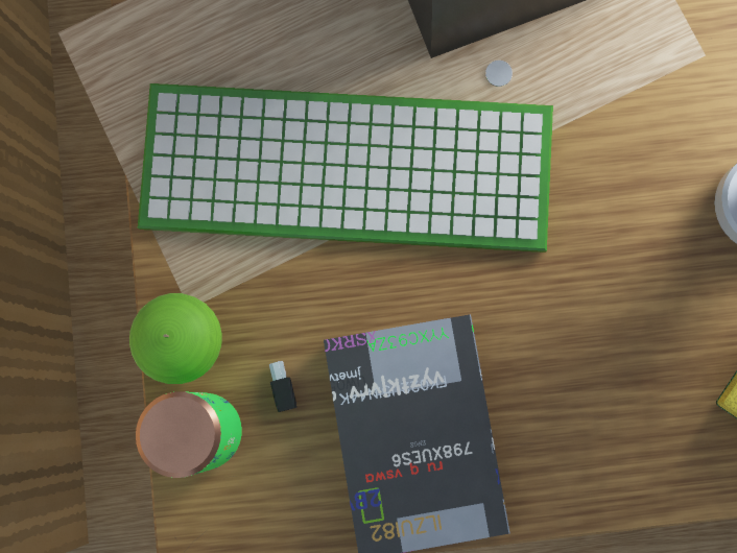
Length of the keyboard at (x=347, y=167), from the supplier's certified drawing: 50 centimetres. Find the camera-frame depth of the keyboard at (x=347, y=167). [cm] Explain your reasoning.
Real span: about 50.0 cm (given)
Opposite edges: (144, 156), (549, 179)
Span in pixels = sqrt((549 - 144)^2 + (179 - 156)^2) = 406 px
Focal length: about 1260 px
Depth = focal length * real span / span in pixels = 1260 * 50.0 / 406 = 155.2 cm
